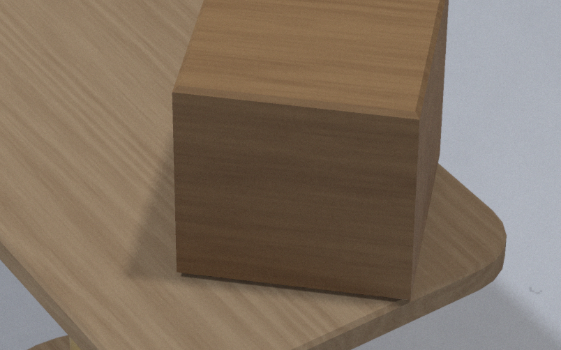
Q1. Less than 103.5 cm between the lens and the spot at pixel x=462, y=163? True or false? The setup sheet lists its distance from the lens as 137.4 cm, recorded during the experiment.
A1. false

